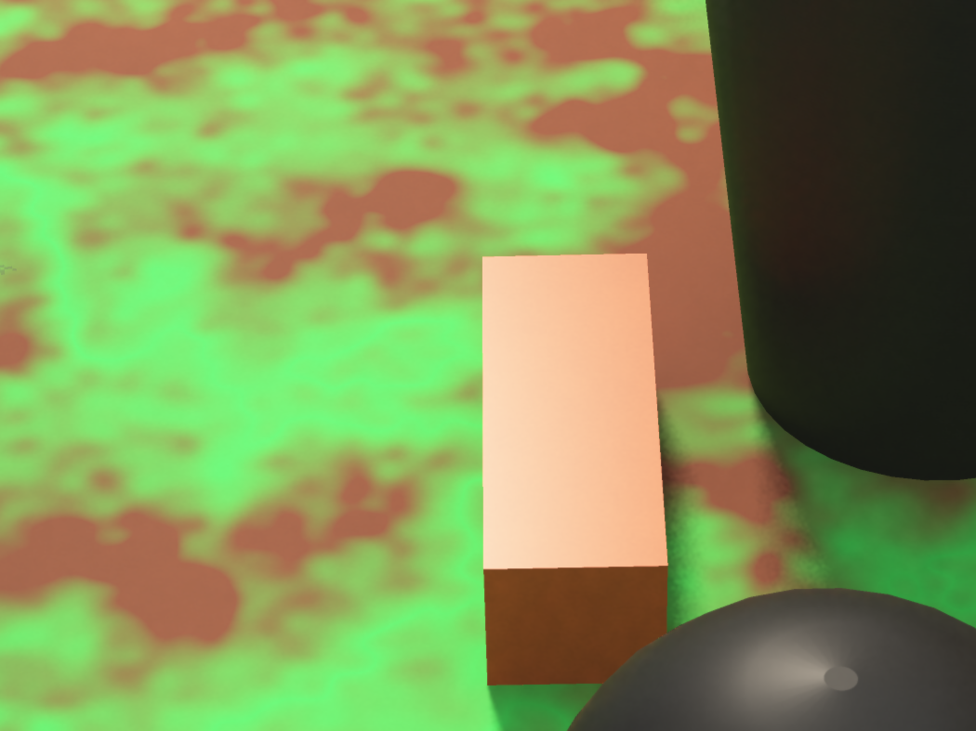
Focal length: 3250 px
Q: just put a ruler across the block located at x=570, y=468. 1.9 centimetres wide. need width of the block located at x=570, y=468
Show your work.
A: True size = 1.9 cm, as given
Answer: 1.9 cm
